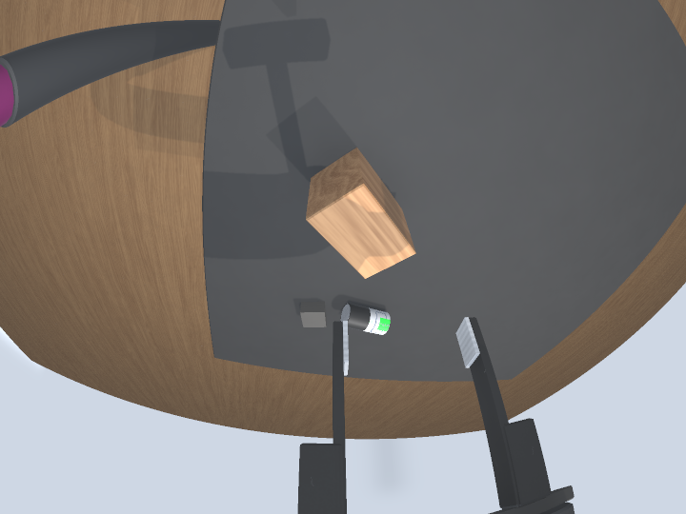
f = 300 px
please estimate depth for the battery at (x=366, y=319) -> 39 cm
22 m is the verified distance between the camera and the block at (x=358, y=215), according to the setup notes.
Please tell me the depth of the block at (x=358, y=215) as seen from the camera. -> About 22 cm, going by the photo. Is 22 m a typo?
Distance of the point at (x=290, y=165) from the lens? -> 26 cm
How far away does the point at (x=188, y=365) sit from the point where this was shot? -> 230 cm
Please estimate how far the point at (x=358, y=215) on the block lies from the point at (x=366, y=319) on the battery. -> 20 cm
